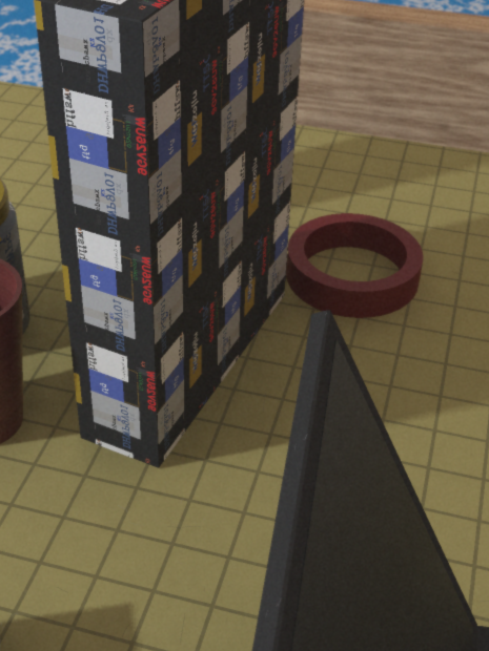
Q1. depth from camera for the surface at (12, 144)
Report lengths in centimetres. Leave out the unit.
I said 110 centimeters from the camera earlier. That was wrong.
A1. 89.6

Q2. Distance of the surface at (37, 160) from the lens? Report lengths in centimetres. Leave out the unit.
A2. 87.6

